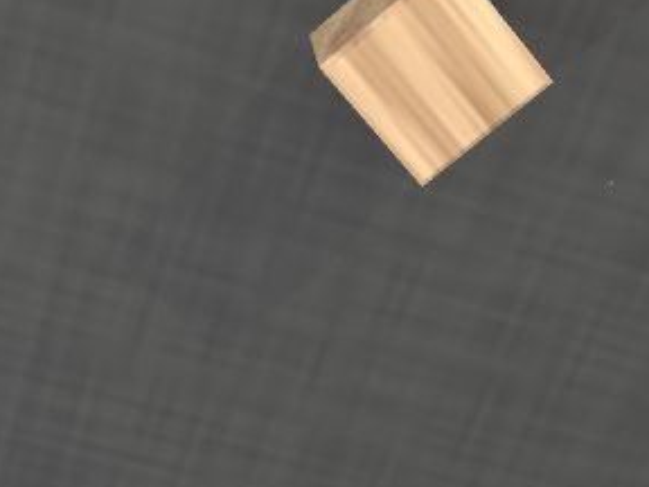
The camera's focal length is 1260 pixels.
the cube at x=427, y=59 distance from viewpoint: 0.223 m
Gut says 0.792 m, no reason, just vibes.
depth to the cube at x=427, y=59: 0.223 m
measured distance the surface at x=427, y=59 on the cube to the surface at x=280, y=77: 0.04 m
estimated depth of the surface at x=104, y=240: 0.262 m
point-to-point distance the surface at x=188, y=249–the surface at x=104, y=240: 0.018 m
